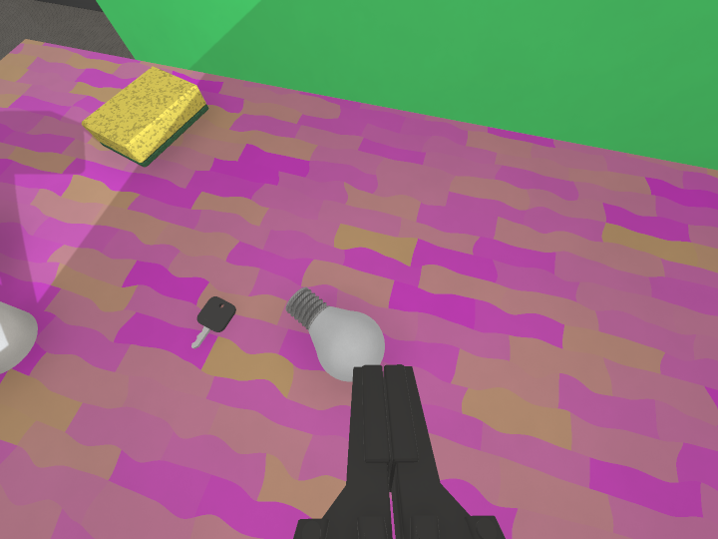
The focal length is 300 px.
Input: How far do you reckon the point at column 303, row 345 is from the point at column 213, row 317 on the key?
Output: 8.2 cm
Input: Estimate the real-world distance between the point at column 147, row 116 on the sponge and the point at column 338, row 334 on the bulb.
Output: 31.5 cm
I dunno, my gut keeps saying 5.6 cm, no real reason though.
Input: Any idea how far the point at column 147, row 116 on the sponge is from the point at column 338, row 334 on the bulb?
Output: 31.5 cm
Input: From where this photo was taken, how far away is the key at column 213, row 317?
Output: 25.8 cm
